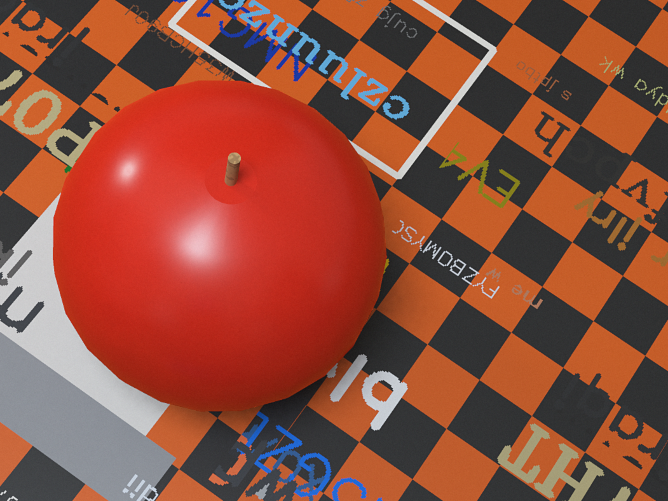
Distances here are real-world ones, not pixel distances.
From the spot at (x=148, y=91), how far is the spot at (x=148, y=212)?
9 centimeters
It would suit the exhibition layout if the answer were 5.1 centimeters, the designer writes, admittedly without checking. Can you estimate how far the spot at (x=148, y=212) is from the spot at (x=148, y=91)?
9 centimeters
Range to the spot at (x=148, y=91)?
37.7 centimeters
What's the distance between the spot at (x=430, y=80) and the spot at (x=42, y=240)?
11 centimeters
